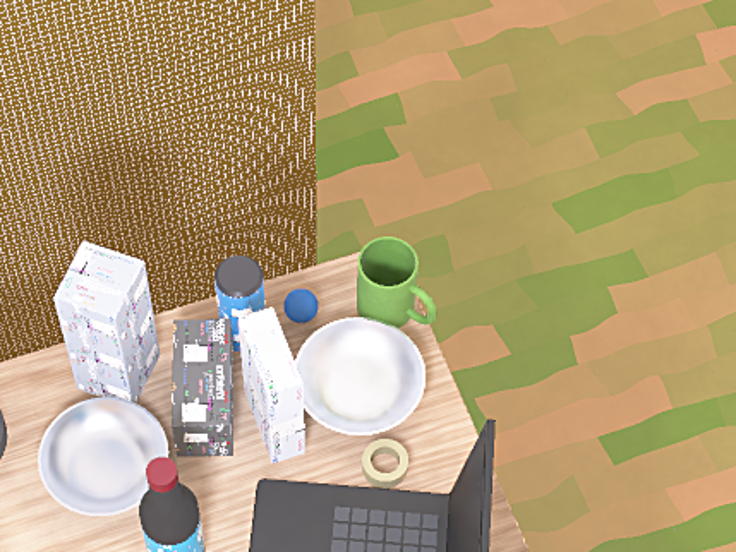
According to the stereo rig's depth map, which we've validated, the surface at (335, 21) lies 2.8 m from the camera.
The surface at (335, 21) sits 2.8 m from the camera.
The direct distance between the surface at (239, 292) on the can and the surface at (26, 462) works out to 0.3 m.
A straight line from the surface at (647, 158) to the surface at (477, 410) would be 0.5 m long.
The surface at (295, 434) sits 1.7 m from the camera.
